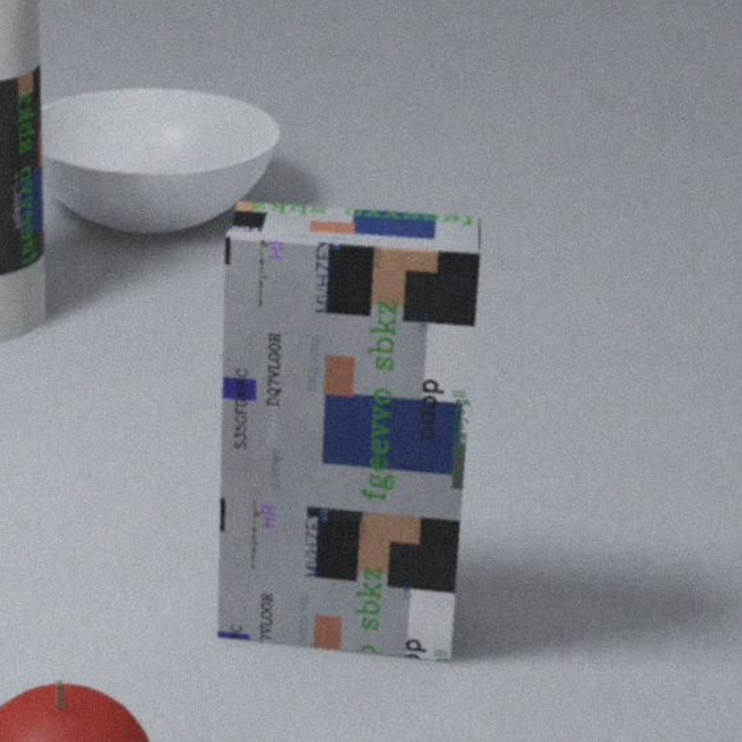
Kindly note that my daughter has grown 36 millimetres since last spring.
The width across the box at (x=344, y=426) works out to 93 millimetres.
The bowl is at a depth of 1212 millimetres.
